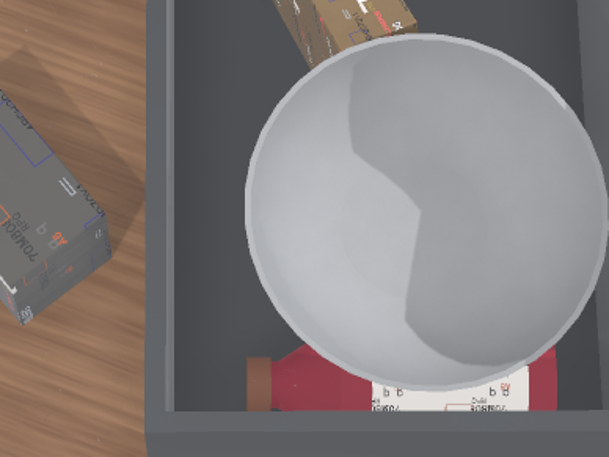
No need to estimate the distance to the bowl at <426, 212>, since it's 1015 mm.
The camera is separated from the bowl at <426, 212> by 1015 mm.
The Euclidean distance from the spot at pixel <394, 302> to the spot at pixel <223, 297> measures 163 mm.
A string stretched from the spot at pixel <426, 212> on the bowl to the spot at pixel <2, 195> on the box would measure 221 mm.
